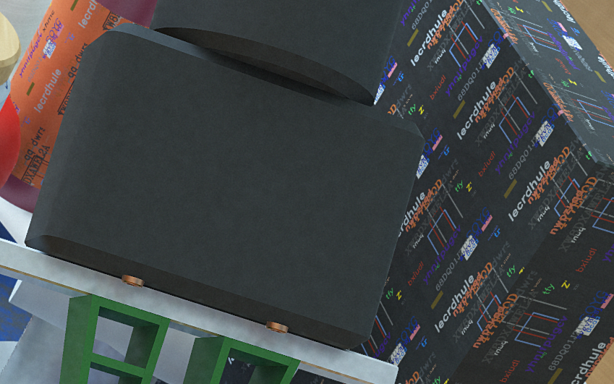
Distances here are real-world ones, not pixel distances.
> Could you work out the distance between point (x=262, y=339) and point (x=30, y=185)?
63.2 centimetres.
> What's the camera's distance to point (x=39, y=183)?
108.3 centimetres.
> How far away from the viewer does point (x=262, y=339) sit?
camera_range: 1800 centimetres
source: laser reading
Roughly 46.6 centimetres. The 1800 centimetres figure must have the wrong number or unit.
